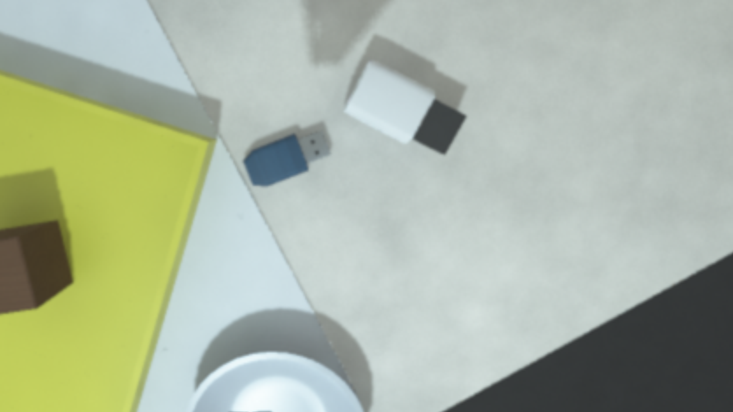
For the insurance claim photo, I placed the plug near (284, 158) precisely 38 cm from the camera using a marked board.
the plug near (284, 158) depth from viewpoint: 38 cm
